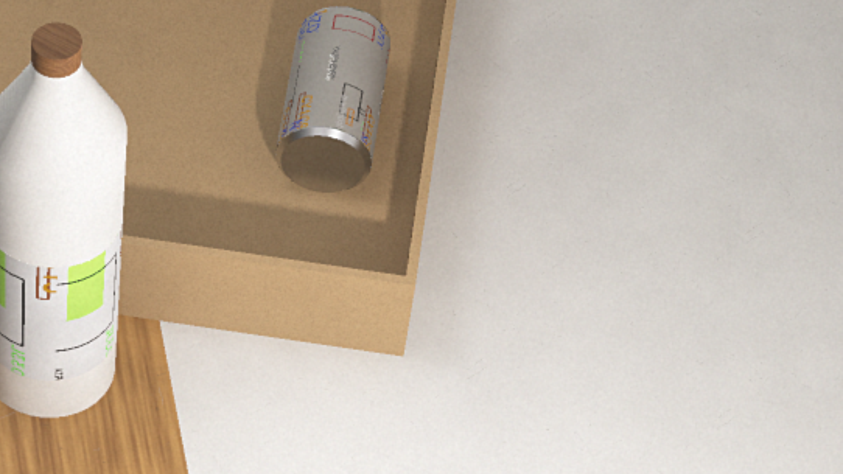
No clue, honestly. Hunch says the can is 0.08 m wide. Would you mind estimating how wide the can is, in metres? 0.06 m
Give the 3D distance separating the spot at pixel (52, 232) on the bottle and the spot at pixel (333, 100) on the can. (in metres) 0.32 m
